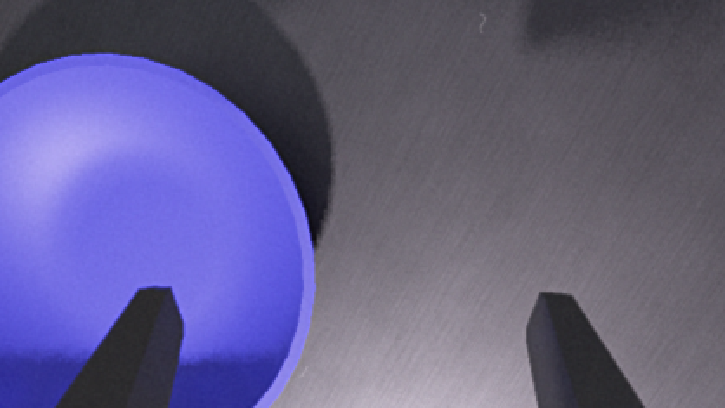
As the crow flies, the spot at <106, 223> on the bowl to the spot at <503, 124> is 12.5cm.
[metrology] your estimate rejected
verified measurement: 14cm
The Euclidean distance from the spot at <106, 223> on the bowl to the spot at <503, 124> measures 14cm.
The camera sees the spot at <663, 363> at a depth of 18.7cm.
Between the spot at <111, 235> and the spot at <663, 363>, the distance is 19.2cm.
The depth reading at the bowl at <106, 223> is 20.4cm.
